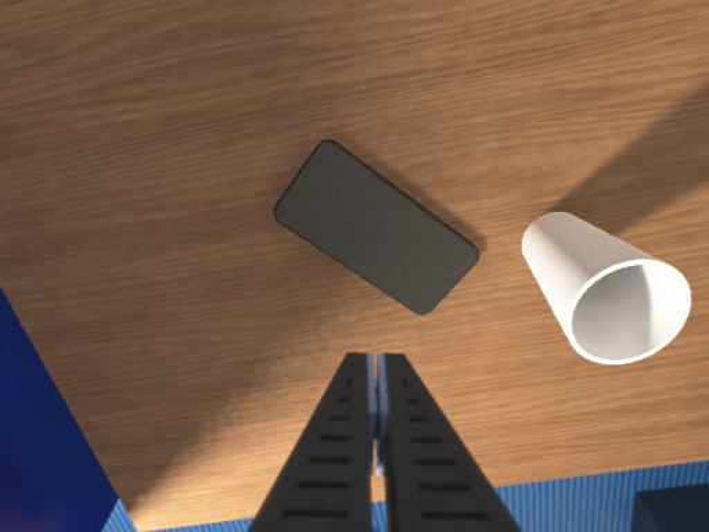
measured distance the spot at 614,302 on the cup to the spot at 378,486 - 12.2 in
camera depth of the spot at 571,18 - 12.3 in
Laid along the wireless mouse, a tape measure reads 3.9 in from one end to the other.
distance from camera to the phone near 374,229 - 14.4 in
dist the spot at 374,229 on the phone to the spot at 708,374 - 13.6 in
